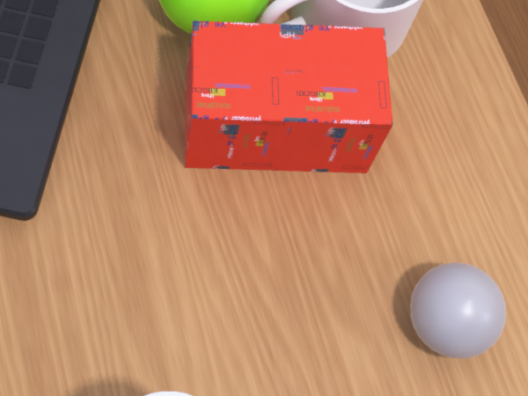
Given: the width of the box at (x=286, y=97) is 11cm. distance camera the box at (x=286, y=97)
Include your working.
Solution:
Physical span = 11.0 cm (as stated)
Opposite edges: (186, 94), (390, 100)
Apparent span = √((390 - 186)² + (100 - 94)²) = 204 px
Focal length ≈ 1070 px
Distance from the camera = focal length · physical span / apparent span = 1070 · 11.0 / 204 = 57.7 cm
